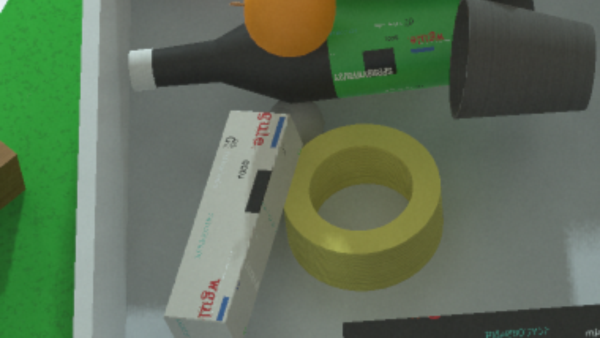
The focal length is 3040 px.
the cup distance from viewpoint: 213 cm.
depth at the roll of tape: 217 cm.
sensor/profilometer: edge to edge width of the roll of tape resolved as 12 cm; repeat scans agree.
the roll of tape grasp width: 12 cm.
